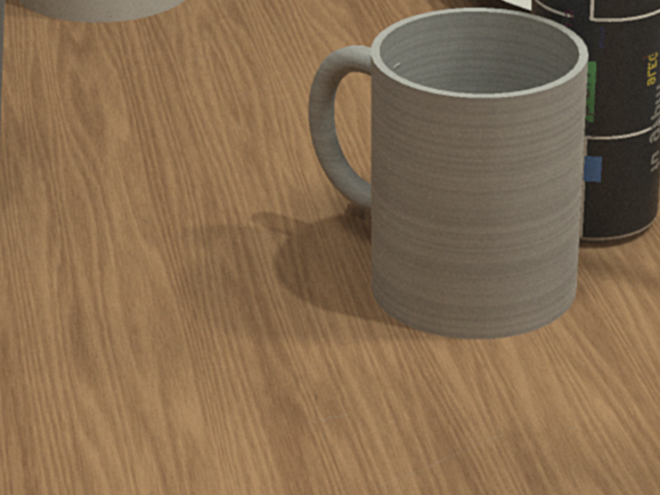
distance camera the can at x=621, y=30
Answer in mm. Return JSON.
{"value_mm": 797}

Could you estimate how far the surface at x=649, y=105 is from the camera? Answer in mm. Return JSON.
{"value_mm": 819}

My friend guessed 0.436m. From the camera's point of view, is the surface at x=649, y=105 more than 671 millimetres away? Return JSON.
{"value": true}

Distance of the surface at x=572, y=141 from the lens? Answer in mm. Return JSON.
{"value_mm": 766}

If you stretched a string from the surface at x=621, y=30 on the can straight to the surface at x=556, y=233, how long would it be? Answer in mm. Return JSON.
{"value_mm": 82}

